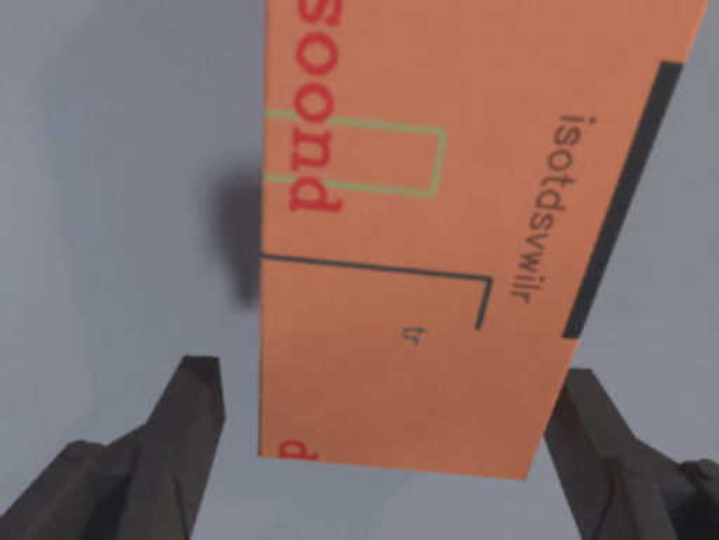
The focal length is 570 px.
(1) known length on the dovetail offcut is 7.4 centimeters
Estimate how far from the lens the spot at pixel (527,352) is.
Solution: 11.2 centimeters.
